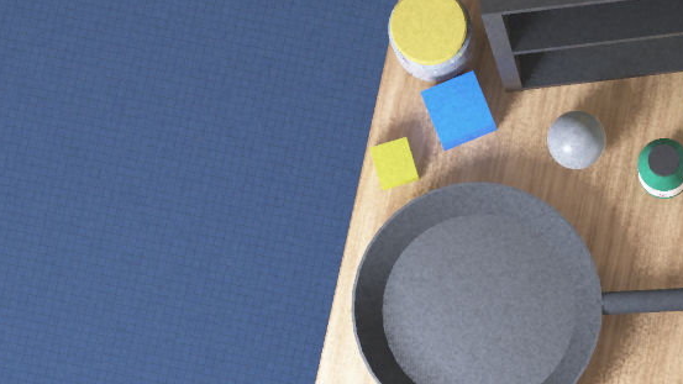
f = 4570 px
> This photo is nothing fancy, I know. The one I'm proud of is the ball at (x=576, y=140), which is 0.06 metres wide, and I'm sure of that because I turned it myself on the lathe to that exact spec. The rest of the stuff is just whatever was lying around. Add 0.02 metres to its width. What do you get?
0.08 metres
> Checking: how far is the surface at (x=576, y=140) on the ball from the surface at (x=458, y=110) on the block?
Approx. 0.13 metres
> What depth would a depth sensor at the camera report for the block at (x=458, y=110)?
Approx. 4.72 metres
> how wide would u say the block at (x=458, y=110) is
Approx. 0.06 metres
